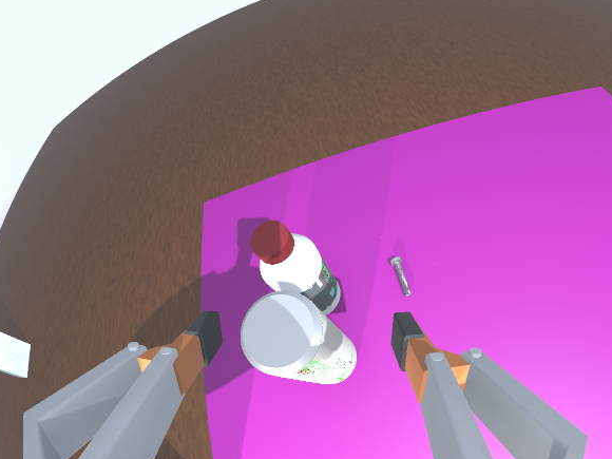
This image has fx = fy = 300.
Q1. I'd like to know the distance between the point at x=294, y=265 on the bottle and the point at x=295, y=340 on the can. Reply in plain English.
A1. It's about 71 mm.

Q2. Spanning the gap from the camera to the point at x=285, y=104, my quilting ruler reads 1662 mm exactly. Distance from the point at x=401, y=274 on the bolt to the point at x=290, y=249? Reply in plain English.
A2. I get 141 mm.

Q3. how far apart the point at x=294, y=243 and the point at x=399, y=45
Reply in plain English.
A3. Straight line: 2009 mm.

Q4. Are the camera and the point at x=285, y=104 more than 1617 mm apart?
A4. Yes

